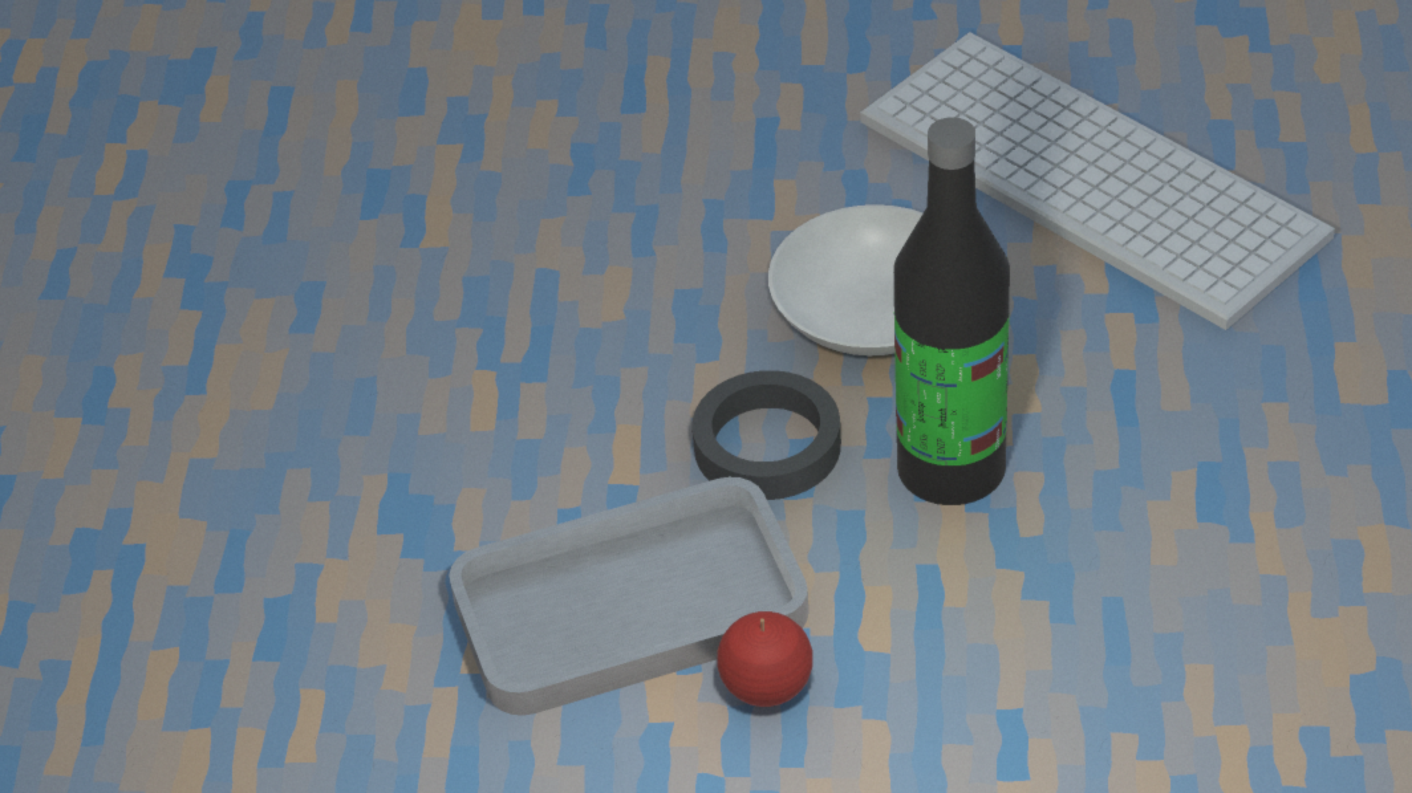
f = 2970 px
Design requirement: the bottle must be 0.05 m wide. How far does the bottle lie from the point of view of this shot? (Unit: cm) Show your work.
True size: about 7.3 cm
Opposite edges: (895, 310), (1007, 310)
Size in the image = 1007 - 895 = 112 px
Depth = focal length * true size / size in the image = 2970 * 7.3 / 112 = 193.6 cm
